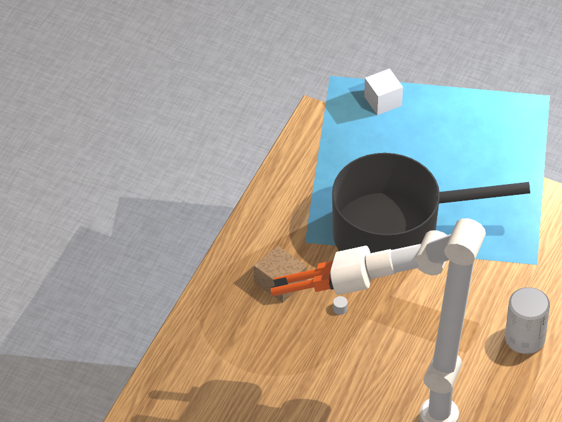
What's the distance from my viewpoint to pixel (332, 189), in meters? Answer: 4.72
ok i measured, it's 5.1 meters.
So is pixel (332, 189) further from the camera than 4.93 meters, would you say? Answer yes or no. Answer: Yes.
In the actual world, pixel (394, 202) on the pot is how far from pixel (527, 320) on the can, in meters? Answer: 0.47
